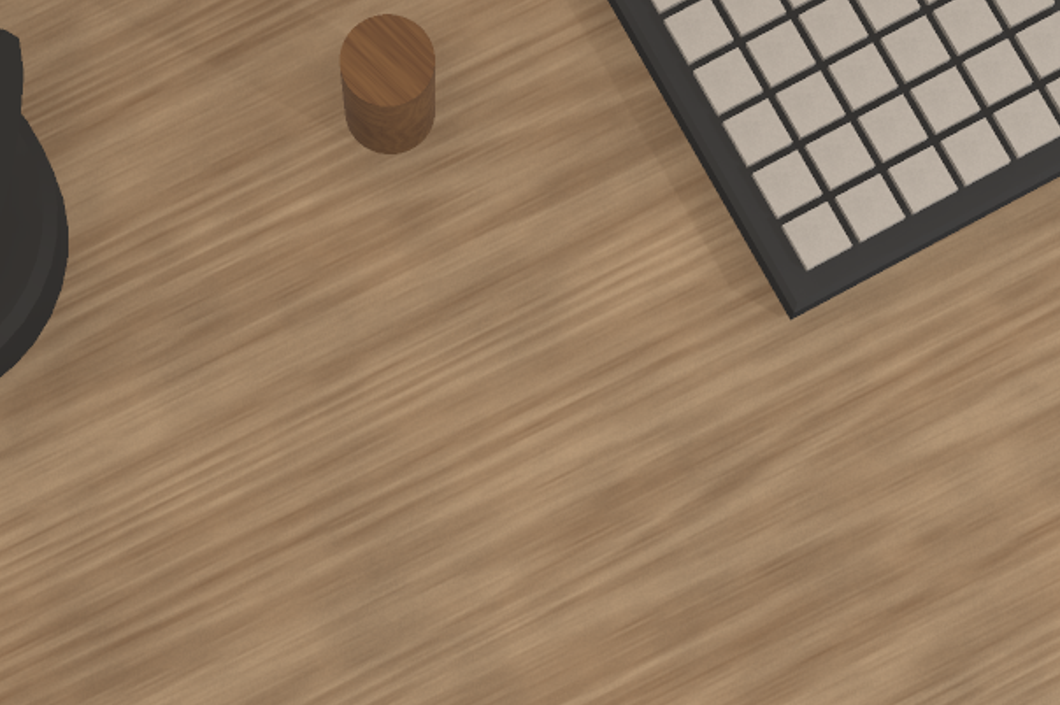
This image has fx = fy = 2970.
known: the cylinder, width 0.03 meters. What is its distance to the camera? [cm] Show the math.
Real size = 3.0 cm (as stated)
Edges: (343, 84), (434, 84)
Size in pixels = 434 − 343 = 91 px
Depth = focal length × real size / size in pixels = 2970 × 3.0 / 91 = 97.9 cm
